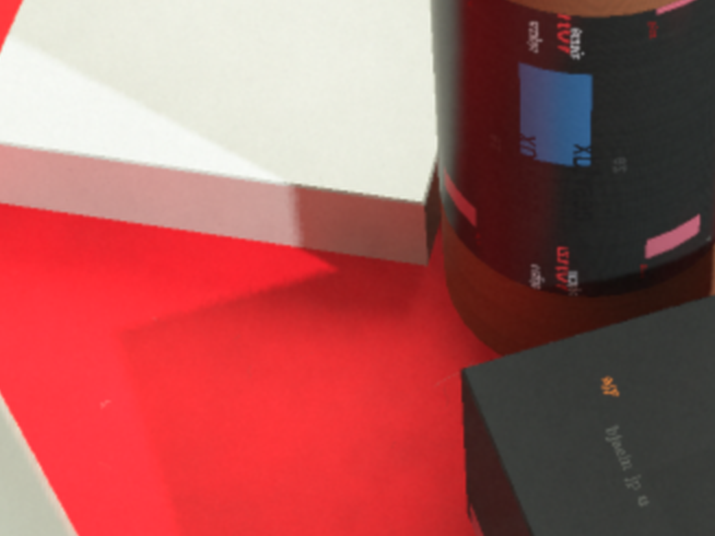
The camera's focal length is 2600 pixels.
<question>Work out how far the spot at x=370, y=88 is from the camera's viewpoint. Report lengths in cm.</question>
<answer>80.4 centimeters</answer>
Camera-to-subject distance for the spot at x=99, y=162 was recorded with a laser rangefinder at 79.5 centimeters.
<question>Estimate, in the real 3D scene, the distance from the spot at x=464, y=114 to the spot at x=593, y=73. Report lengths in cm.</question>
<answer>5.2 centimeters</answer>
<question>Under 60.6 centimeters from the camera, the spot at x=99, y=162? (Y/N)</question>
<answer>N</answer>
